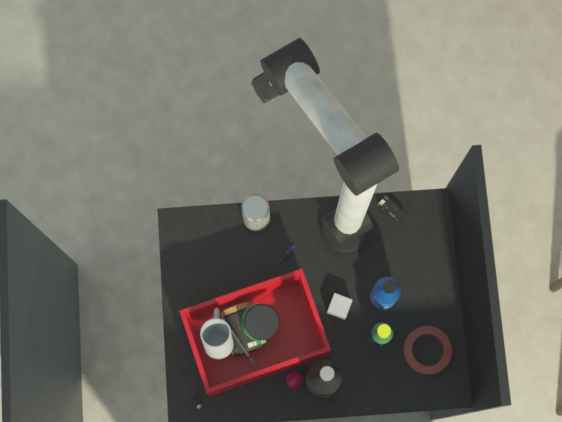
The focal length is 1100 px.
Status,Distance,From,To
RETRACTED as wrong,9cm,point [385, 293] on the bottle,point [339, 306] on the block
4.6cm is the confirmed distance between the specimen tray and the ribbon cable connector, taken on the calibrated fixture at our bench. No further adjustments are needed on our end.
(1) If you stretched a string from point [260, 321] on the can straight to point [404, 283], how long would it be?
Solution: 38cm.
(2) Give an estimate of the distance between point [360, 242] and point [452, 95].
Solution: 108cm.
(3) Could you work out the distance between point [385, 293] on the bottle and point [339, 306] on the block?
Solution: 15cm.
